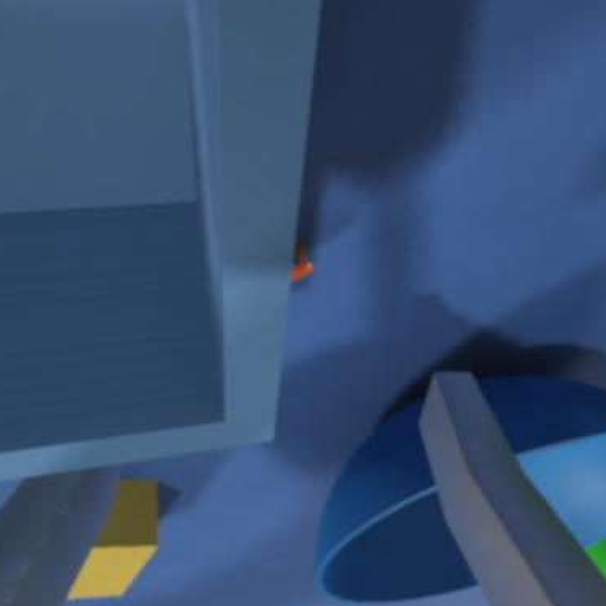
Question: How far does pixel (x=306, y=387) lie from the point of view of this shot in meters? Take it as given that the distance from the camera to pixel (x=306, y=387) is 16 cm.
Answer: 0.16 meters

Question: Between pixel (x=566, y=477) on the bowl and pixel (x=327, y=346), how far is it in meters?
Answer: about 0.134 meters

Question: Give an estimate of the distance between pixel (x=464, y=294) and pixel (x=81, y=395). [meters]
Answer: about 0.11 meters

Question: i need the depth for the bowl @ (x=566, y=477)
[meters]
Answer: about 0.215 meters

